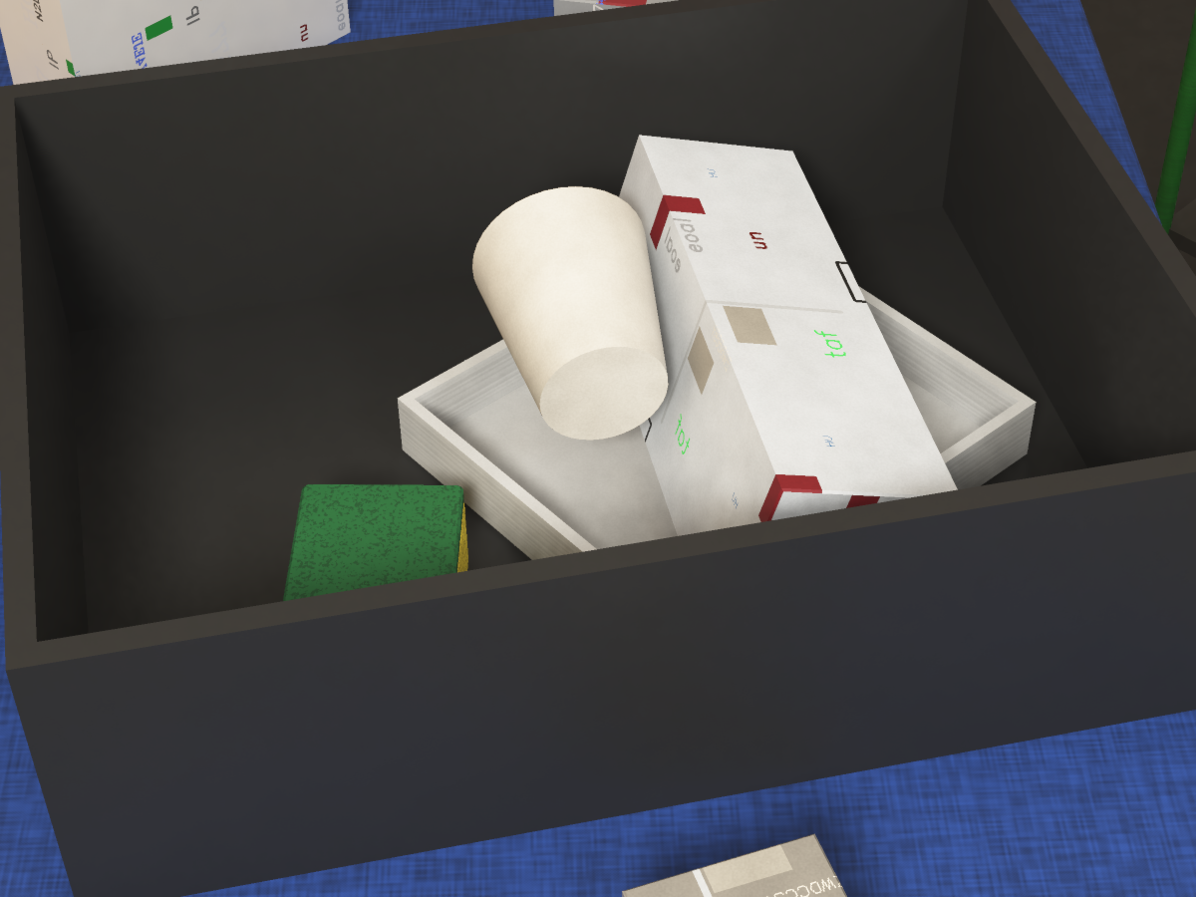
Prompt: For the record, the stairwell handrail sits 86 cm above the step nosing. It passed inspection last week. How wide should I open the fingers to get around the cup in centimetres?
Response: Roughly 5.9 cm.

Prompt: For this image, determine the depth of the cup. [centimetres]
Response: Roughly 77 cm from the viewpoint.

